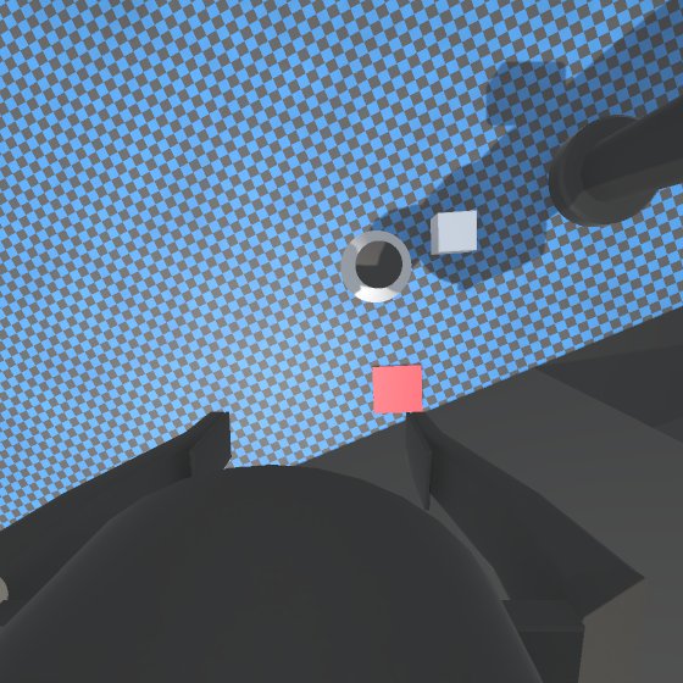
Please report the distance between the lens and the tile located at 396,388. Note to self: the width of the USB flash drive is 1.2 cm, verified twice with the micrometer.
36.8 cm
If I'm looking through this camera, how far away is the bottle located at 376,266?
22.7 cm
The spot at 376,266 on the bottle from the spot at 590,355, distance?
125 cm
